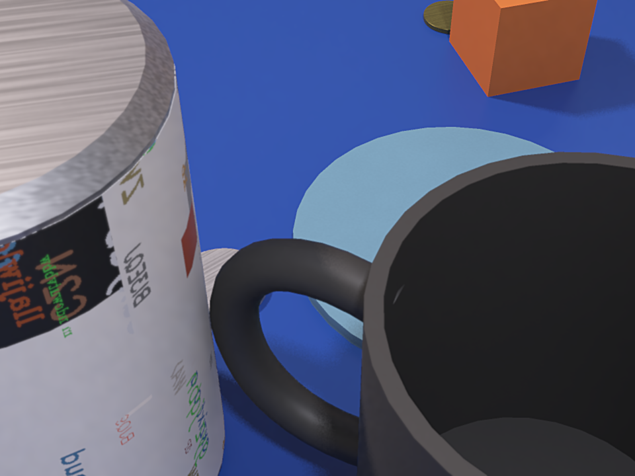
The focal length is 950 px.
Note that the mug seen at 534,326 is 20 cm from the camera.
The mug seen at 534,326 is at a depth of 20 cm.
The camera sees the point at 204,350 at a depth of 19 cm.
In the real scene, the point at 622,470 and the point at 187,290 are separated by 11 cm, point to point.
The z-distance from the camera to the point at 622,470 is 21 cm.
